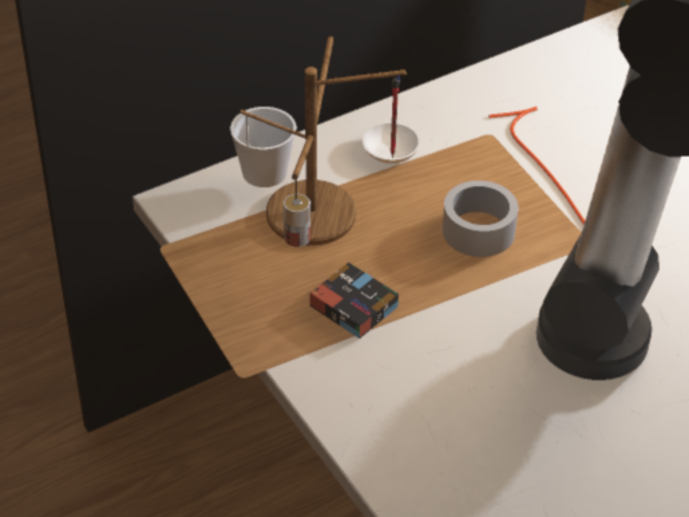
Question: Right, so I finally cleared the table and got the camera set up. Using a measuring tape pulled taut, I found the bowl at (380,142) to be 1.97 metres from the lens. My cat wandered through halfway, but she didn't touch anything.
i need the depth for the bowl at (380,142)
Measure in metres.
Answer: 1.97

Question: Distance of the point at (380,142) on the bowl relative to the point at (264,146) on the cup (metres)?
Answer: 0.16

